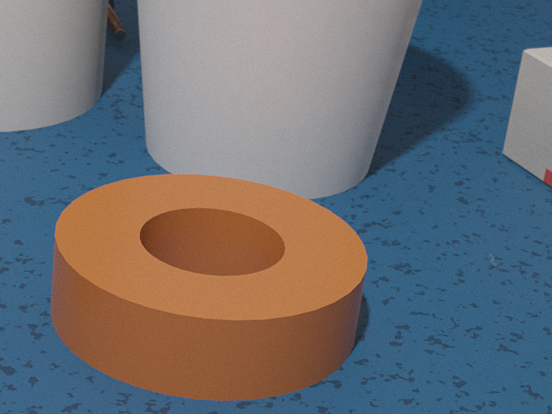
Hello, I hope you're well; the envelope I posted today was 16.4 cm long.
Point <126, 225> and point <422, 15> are 25.5 cm apart.
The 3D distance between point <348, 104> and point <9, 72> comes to 9.4 cm.
